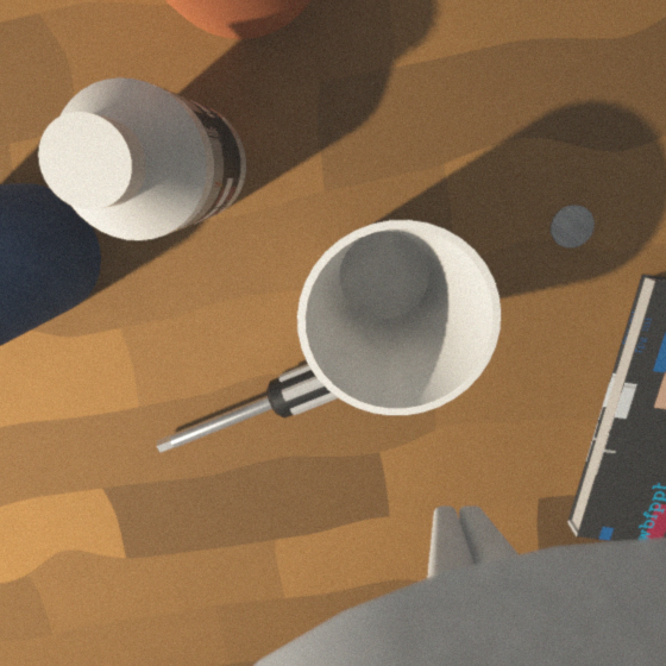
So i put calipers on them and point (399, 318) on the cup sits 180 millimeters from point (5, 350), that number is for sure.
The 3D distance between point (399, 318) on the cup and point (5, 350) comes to 180 millimeters.
